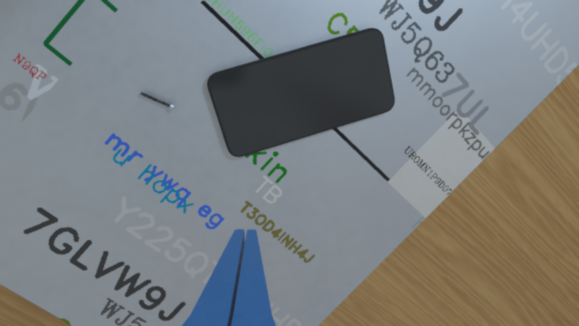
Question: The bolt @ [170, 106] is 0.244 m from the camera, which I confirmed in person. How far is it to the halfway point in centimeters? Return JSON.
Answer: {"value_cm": 12.2}

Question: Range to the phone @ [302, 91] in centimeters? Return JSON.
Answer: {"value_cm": 25.3}

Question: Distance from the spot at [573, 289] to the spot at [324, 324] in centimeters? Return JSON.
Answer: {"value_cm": 65}

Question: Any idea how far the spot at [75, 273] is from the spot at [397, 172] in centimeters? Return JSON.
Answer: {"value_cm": 20.8}

